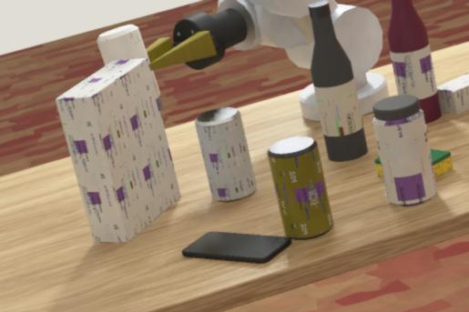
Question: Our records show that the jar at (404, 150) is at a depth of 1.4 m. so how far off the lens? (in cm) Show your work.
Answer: Distance = 140.0 cm (as stated)
Answer: 140.0 cm
